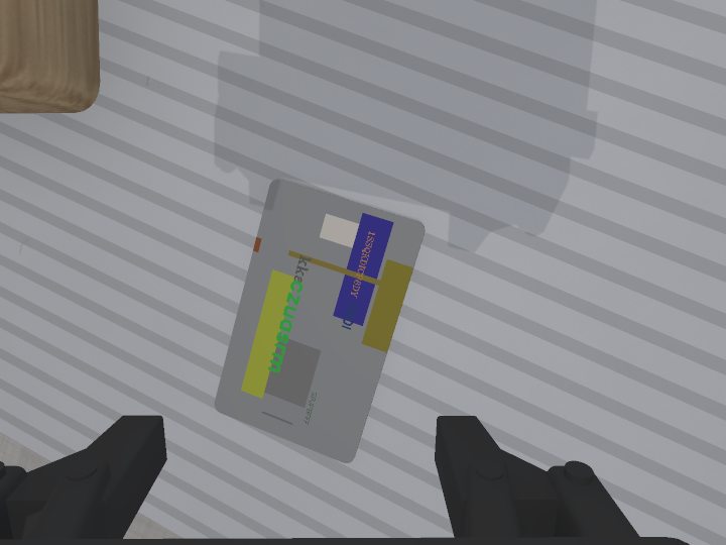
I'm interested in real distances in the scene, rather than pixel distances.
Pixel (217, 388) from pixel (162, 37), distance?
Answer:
Around 12.3 cm
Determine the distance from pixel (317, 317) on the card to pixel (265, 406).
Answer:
Around 3.8 cm
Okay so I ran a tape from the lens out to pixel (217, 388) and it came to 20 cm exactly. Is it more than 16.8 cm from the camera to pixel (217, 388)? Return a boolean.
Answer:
True
